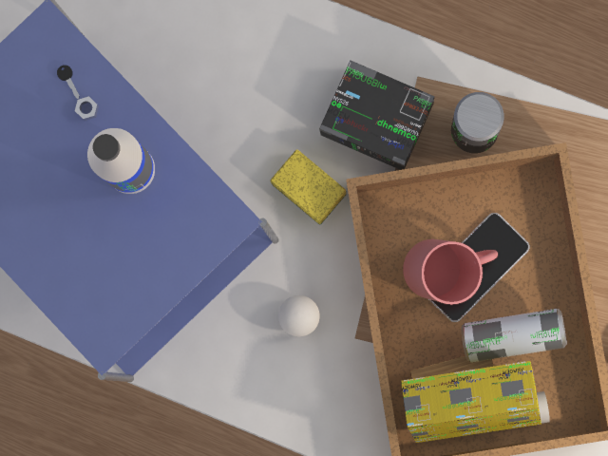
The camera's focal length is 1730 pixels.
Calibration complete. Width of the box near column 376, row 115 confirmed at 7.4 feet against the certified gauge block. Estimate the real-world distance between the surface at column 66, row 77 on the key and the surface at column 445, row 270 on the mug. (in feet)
1.9 feet.
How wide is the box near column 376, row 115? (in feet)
That 7.4 feet doesn't fit this picture. I'd estimate 0.4 feet.
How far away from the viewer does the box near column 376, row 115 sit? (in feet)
7.7 feet.
